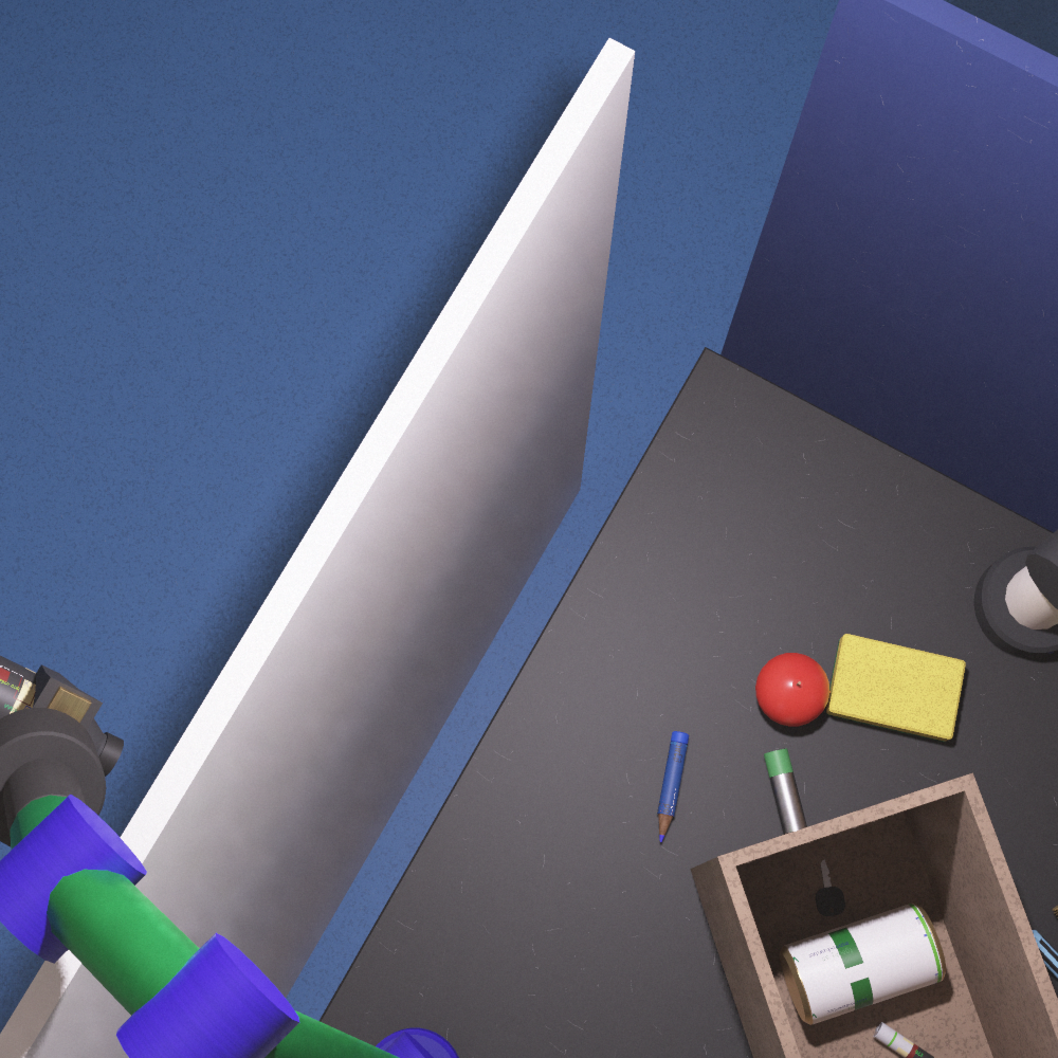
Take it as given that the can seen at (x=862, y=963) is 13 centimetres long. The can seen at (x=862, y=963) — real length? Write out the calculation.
True size ≈ 13.0 cm (as stated)
So the length is 13.0 cm.
